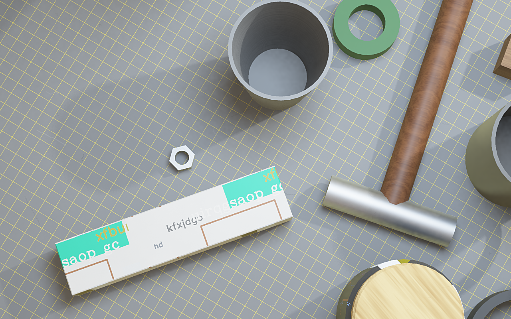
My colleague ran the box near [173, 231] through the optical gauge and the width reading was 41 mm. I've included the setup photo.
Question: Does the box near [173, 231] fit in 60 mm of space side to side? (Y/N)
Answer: Y

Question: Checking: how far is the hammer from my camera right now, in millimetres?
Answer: 799

